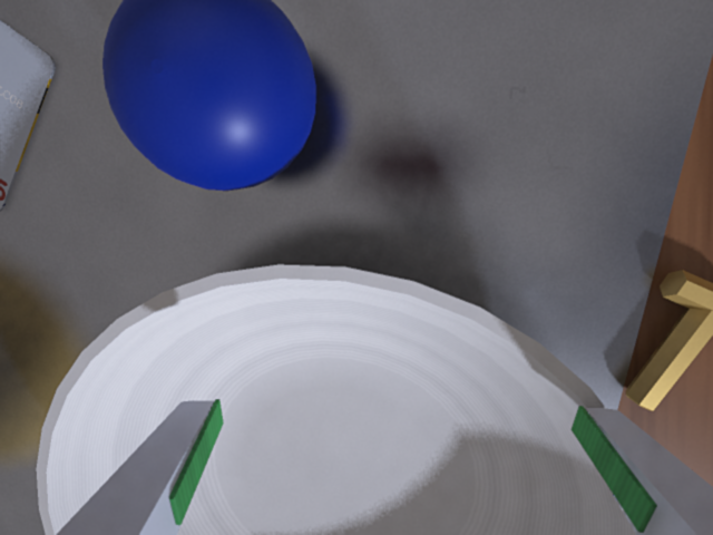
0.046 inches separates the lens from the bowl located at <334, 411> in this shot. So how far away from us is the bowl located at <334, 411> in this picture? Roughly 5 inches. The 0.046 inches figure must have the wrong number or unit.
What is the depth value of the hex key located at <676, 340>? about 4 inches
